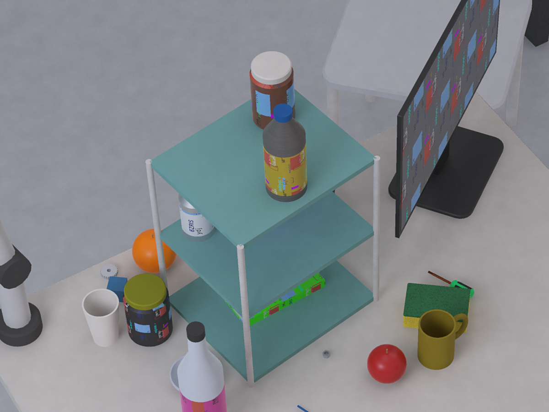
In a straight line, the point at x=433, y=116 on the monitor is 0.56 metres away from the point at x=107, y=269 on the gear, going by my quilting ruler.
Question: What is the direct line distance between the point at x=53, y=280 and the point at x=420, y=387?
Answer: 1.34 metres

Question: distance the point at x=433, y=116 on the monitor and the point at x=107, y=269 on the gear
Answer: 0.56 metres

